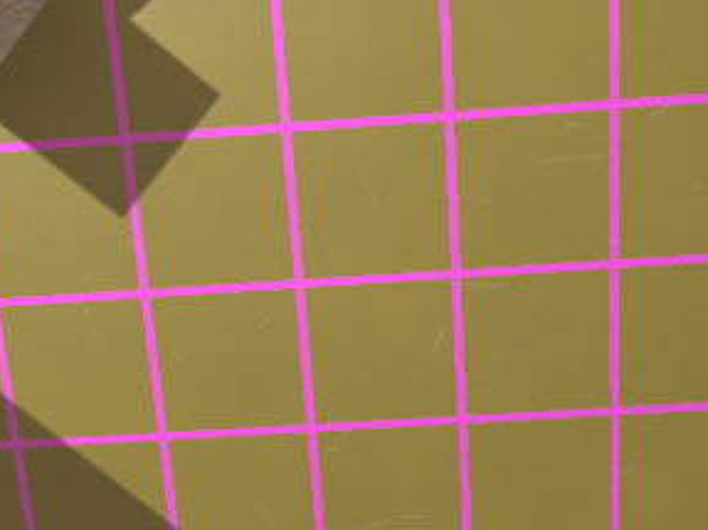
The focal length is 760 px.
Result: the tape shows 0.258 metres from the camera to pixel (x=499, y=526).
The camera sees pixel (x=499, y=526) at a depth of 0.258 metres.
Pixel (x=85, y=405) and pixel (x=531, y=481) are 0.146 metres apart.
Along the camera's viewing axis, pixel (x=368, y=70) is 0.219 metres out.
